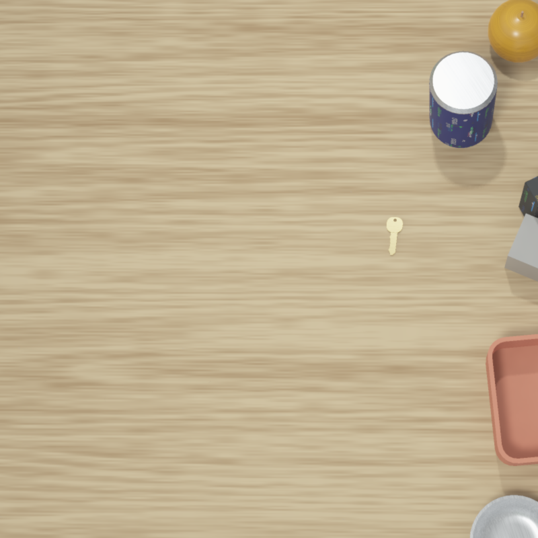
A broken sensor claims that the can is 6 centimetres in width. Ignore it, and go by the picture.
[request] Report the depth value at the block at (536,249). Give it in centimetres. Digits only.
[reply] 111
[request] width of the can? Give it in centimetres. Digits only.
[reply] 7
